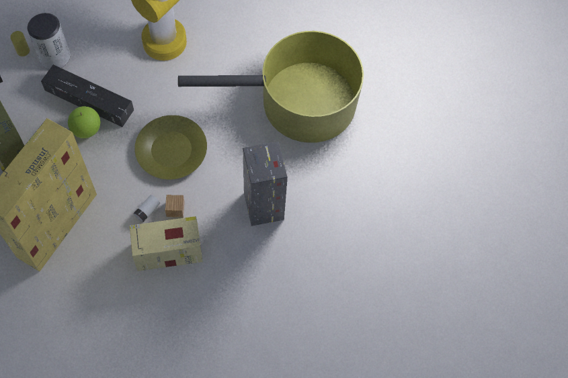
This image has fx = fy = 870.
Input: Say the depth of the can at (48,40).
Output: 1.76 metres
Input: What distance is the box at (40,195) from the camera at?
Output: 1.5 metres
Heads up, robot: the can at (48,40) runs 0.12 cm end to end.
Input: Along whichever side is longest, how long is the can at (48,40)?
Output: That 0.12 cm doesn't fit this picture. I'd estimate 0.12 metres.
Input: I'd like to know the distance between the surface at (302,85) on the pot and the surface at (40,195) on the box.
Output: 0.62 metres
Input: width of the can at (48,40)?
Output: 0.06 metres
